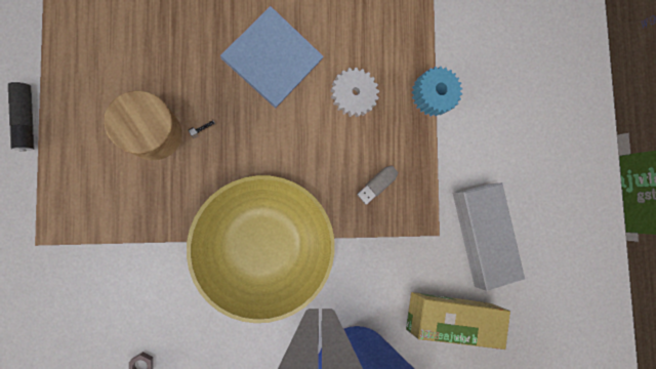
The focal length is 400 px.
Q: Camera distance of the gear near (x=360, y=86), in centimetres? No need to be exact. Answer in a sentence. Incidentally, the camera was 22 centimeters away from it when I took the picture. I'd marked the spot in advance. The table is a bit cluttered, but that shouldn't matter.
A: The answer is 22 centimeters.
